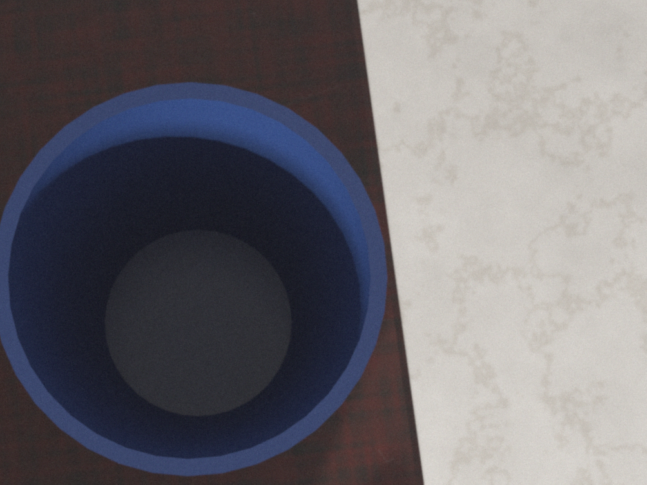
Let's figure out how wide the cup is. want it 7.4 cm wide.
7.1 cm
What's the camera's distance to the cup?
43.3 cm
